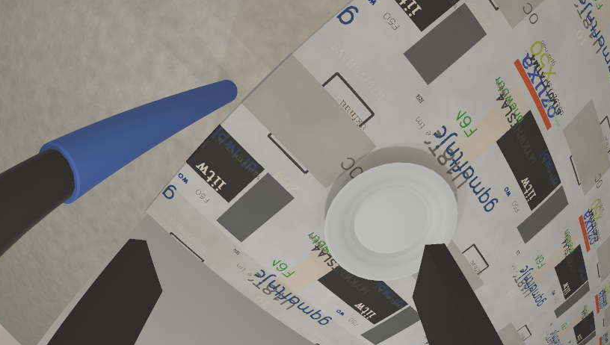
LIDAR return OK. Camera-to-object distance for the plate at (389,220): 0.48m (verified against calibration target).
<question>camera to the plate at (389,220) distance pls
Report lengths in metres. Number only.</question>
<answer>0.48</answer>
